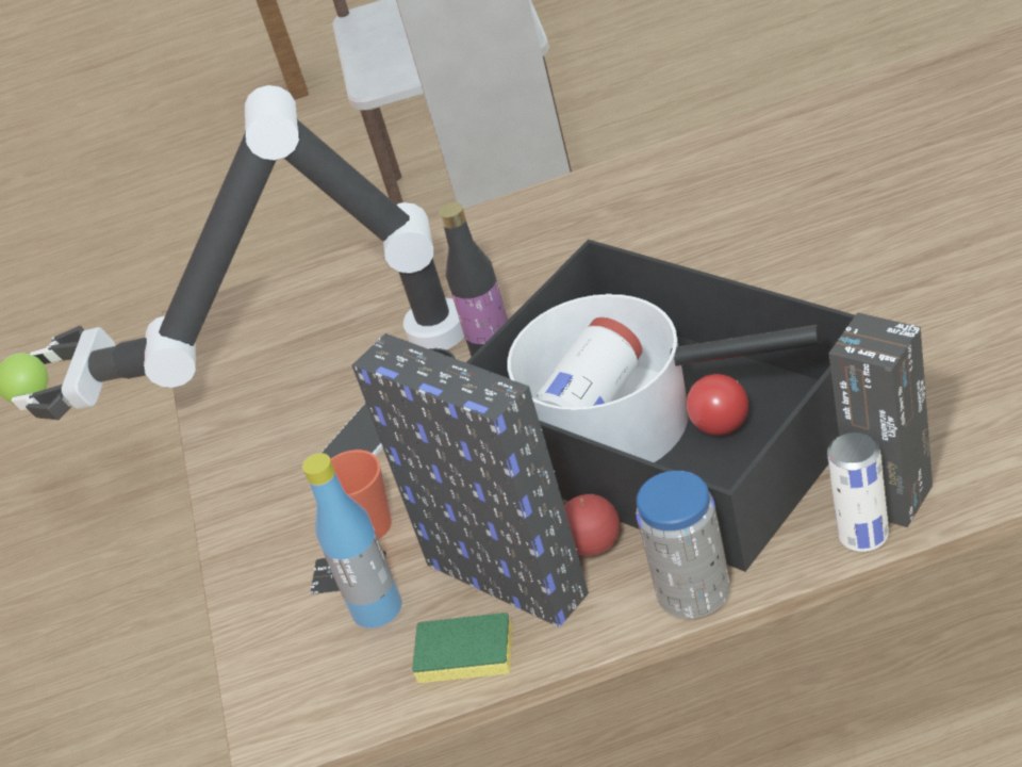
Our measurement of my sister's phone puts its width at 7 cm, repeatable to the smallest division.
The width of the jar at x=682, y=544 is 8 cm.
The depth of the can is 170 cm.
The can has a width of 5 cm.
